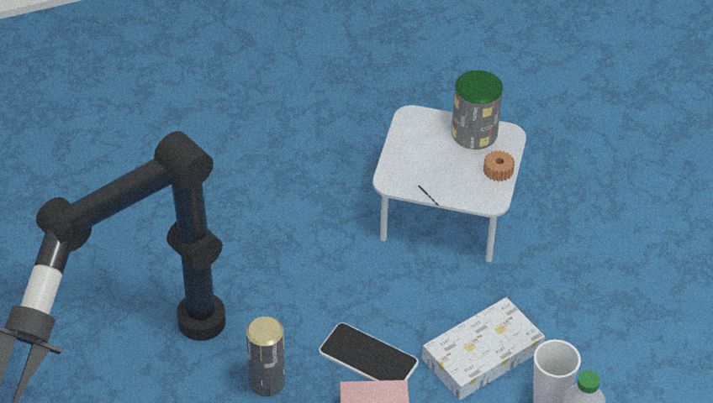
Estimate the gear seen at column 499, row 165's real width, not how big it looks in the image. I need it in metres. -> About 0.05 m.
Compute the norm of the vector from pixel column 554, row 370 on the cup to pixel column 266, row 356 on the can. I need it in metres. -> My estimate is 0.42 m.
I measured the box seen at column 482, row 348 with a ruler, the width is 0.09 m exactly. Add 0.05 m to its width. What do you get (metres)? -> That comes to 0.14 m.
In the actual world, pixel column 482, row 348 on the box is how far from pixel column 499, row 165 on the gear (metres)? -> Straight line: 0.27 m.
